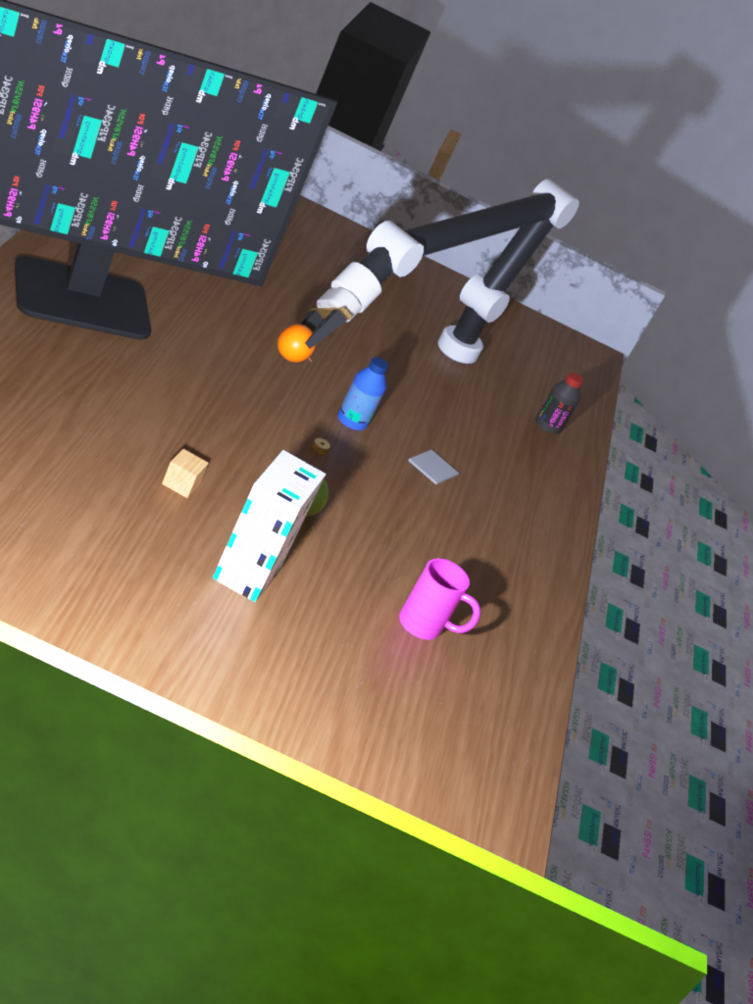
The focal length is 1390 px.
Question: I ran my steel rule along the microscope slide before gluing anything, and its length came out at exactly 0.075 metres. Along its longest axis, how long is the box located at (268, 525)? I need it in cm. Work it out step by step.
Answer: Depth ≈ 188.2 cm
Edges: (236, 590), (299, 459)
Span in the image = √((299 - 236)² + (590 - 459)²) = 145 px
Real span = depth × span in the image / focal length = 188.2 × 145 / 1390 = 19.6 cm
